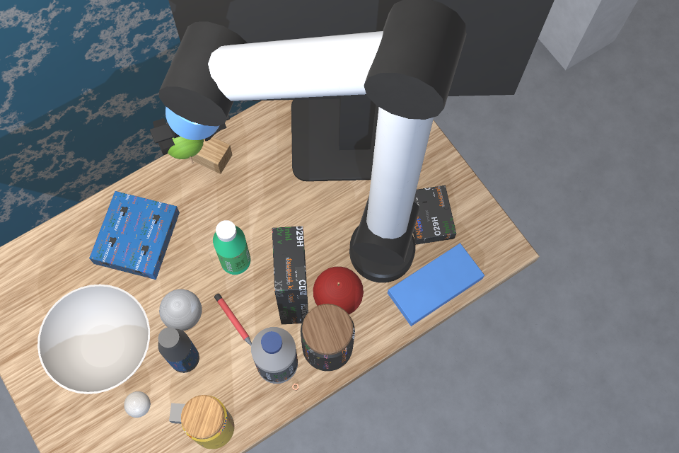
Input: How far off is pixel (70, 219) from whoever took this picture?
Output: 140.7 cm.
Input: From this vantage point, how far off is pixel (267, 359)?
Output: 120.3 cm.
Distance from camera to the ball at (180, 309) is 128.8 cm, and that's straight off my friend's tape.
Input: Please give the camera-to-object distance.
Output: 128.8 cm.
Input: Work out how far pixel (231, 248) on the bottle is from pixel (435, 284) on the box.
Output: 33.7 cm.
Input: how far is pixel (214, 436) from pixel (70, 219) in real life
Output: 47.6 cm.
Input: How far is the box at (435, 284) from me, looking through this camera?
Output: 135.4 cm.
